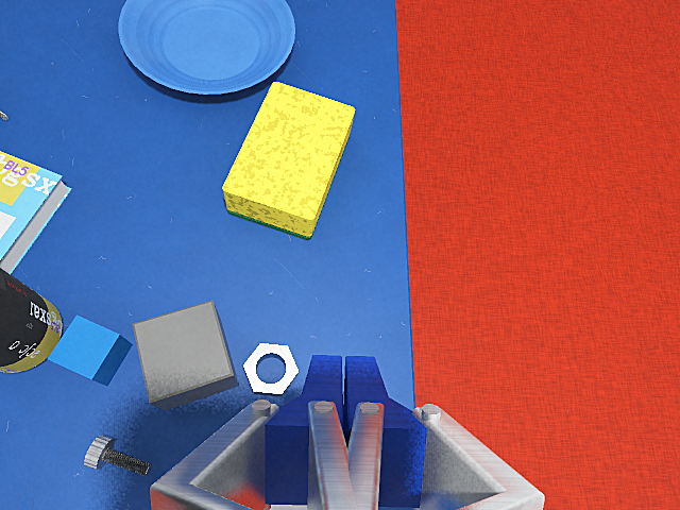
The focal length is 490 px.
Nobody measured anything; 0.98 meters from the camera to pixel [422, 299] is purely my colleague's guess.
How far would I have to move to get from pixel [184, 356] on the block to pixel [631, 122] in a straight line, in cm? 156.3 cm
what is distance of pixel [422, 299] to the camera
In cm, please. 116.8 cm
